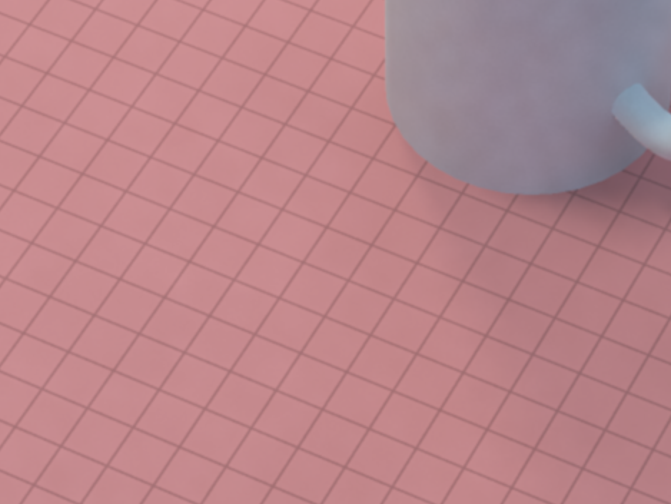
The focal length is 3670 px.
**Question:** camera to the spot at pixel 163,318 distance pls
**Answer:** 87.9 centimeters

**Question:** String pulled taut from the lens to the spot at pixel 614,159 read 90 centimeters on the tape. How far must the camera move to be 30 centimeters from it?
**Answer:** 60 centimeters

